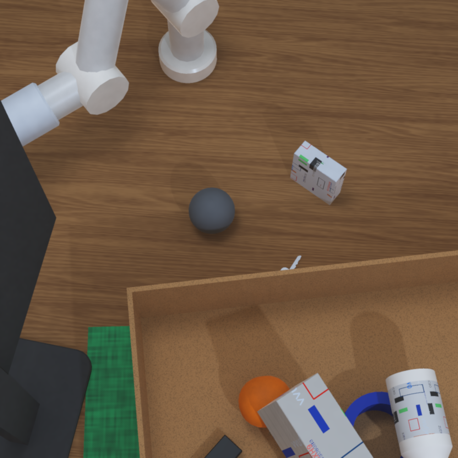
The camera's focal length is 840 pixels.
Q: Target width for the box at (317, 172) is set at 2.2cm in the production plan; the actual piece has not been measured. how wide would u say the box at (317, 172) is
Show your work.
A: Depth ≈ 120.8 cm
Edge pixels: (293, 156), (340, 188)
Size in pixels = √((340 − 293)² + (188 − 156)²) = 57 px
Real size = depth × size in pixels / focal length = 120.8 × 57 / 840 = 8.2 cm
